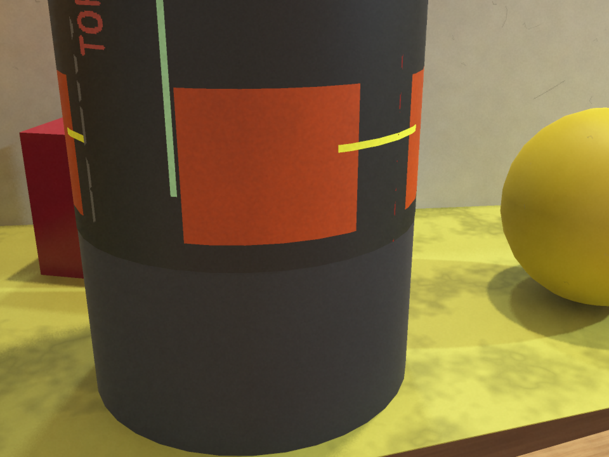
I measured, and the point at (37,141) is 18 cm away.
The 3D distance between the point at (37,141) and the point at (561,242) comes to 13.7 cm.
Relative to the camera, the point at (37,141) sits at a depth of 18 cm.
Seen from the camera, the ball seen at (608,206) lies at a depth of 14.8 cm.
